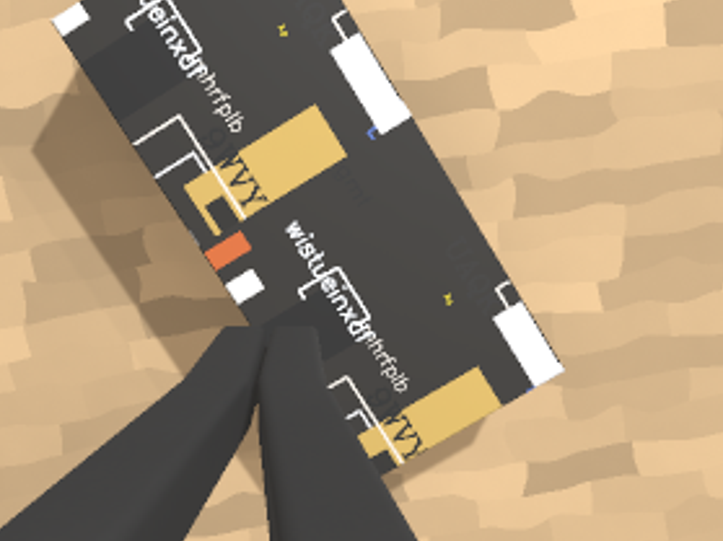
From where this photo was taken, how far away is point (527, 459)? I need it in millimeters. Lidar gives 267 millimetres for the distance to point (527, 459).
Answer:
267 millimetres
